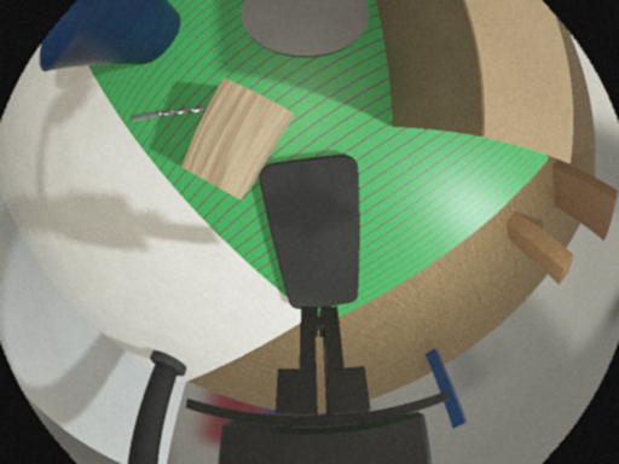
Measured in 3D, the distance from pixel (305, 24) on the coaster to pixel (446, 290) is 84.6 inches.
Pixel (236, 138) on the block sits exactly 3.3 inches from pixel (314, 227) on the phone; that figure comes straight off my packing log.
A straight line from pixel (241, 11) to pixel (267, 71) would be 2.3 inches long.
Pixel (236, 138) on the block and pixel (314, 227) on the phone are 3.3 inches apart.
